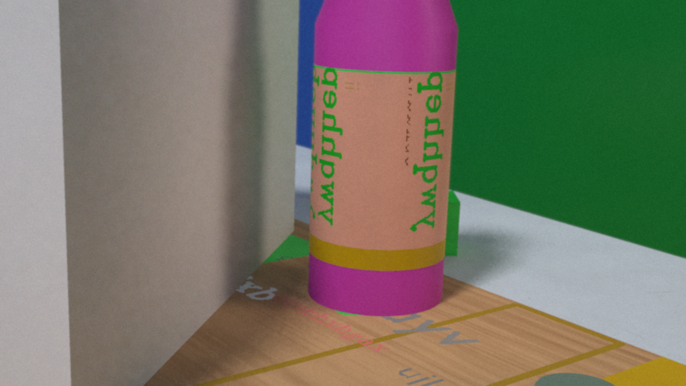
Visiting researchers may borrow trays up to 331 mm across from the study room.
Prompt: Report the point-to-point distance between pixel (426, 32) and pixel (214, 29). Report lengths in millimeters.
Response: 63

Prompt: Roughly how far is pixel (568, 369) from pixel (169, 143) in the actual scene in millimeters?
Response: 125

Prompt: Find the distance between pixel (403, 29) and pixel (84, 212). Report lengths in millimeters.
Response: 117

